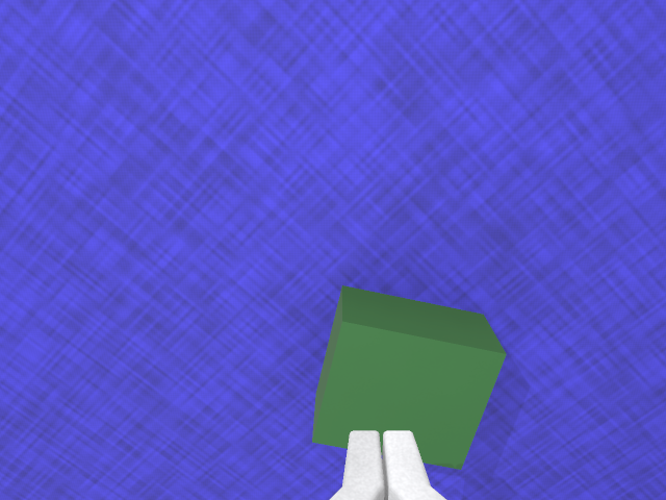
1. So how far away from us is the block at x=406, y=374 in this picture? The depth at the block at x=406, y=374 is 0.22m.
0.22m
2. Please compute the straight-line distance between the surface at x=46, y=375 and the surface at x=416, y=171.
0.223m
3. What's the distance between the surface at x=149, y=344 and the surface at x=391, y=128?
0.165m
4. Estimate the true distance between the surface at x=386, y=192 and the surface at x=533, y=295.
0.091m
